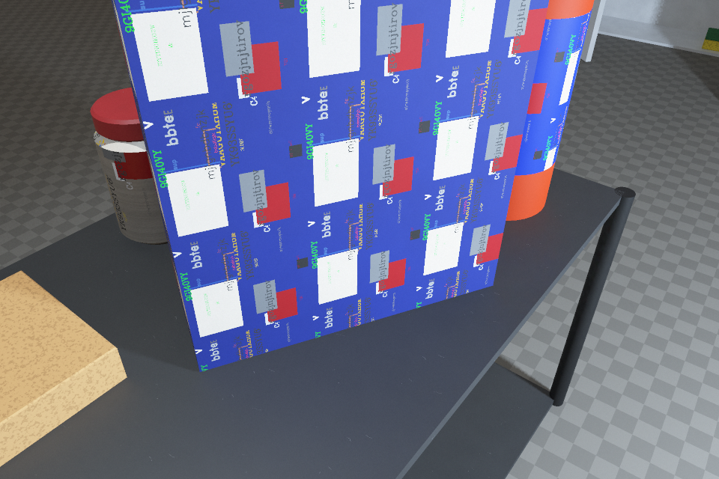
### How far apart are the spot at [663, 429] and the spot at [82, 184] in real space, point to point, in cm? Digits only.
91.1

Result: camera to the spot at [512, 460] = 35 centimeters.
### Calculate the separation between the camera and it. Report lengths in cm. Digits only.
35

